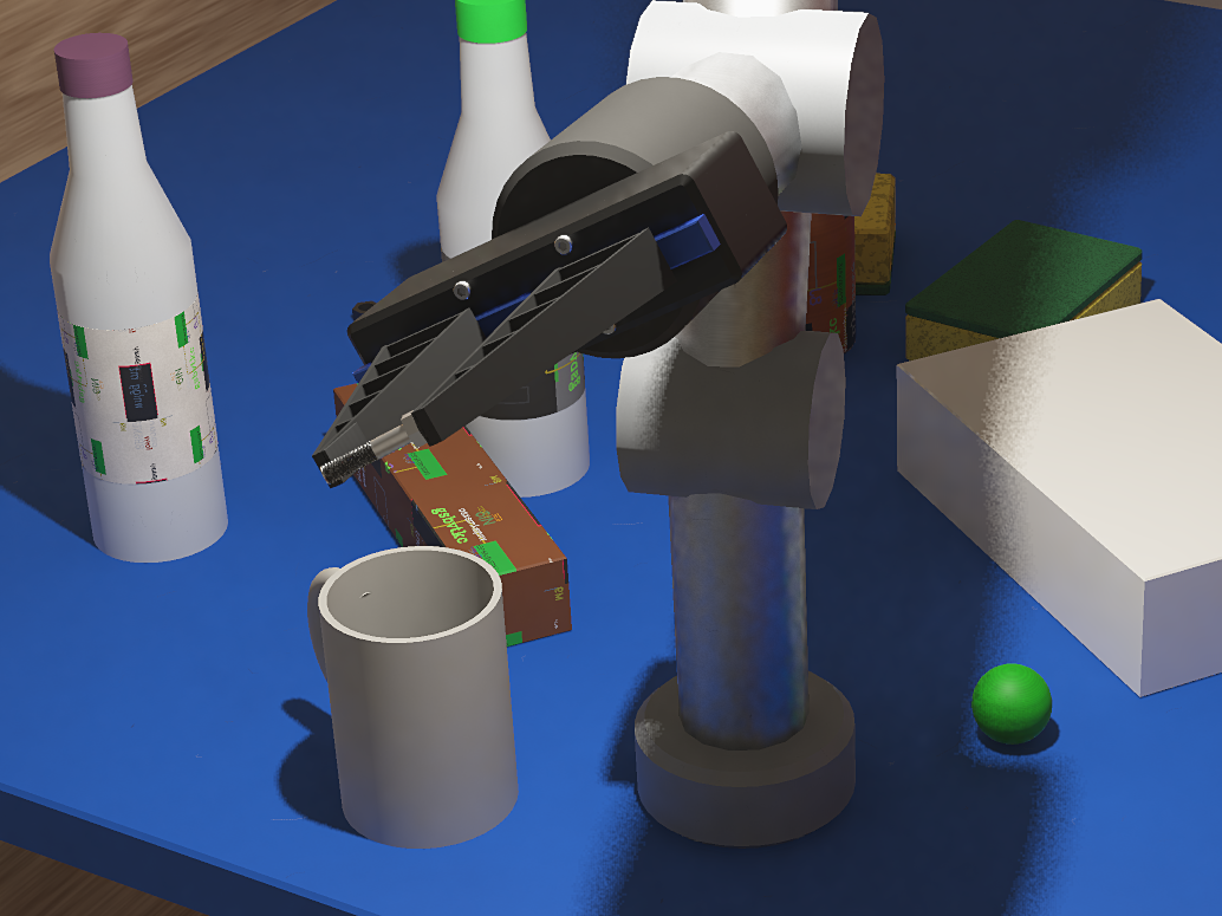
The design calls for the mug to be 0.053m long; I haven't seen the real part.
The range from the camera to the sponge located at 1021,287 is 1.464m.
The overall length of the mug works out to 0.114m.
